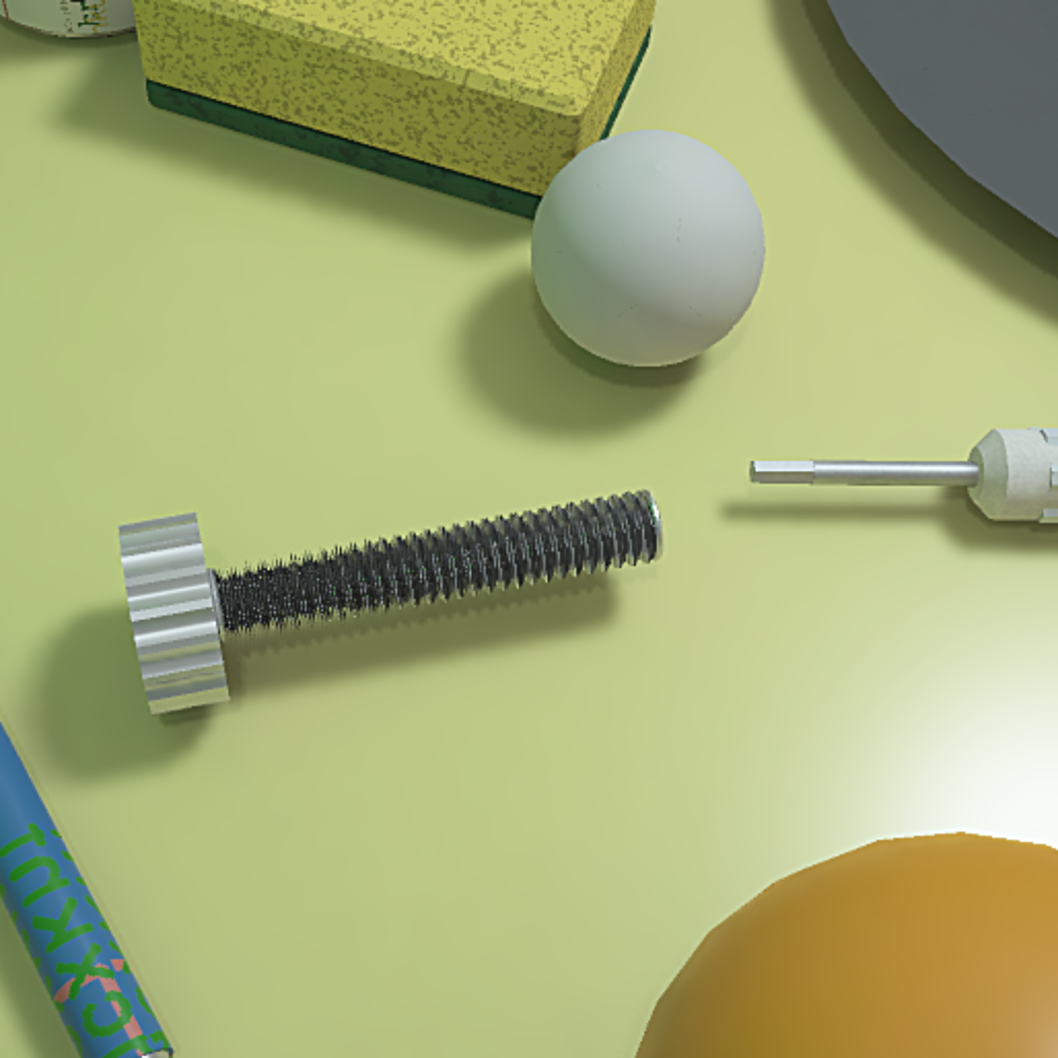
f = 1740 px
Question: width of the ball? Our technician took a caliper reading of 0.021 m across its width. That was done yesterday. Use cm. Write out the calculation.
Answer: Real span = 2.1 cm, as given
No estimate is needed, so the answer is 2.1 cm.
